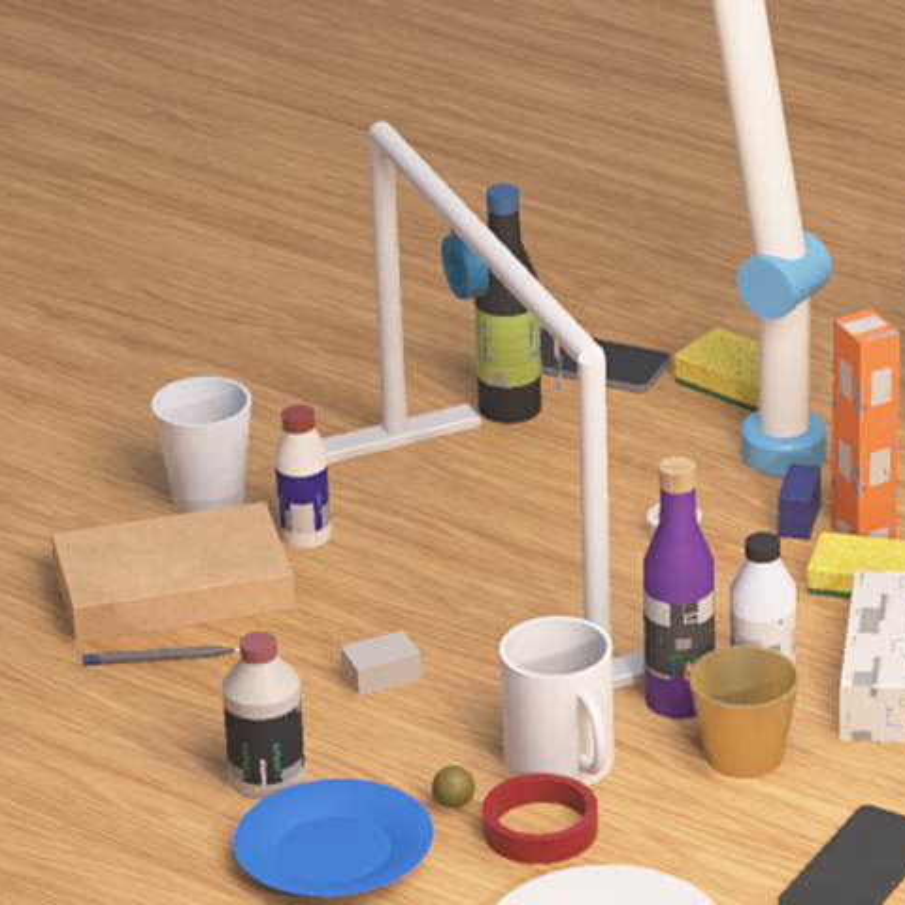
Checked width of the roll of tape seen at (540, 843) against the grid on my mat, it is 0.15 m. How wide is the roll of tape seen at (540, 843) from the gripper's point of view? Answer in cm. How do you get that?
True size ~ 15.0 cm (from the question)
So the width is 15.0 cm.
